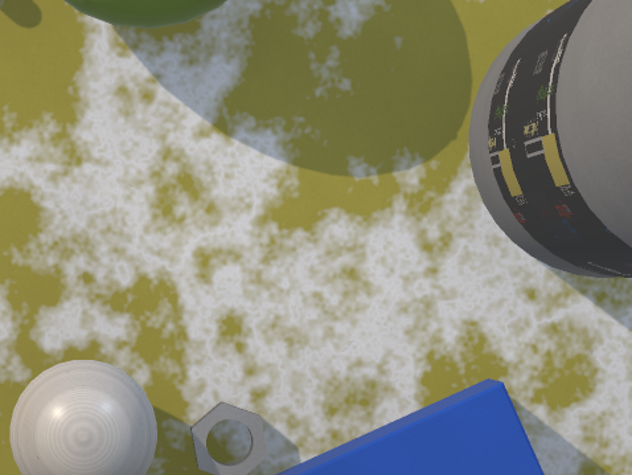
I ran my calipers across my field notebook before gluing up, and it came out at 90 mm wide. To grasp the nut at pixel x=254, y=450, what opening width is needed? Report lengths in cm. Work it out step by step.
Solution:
Distance ≈ 78.0 cm
Edges: (199, 467), (259, 415)
Apparent size = √((259 - 199)² + (467 - 415)²) = 79 px
Focal length ≈ 2860 px
True size = distance × apparent size / focal length = 78.0 × 79 / 2860 = 2.2 cm
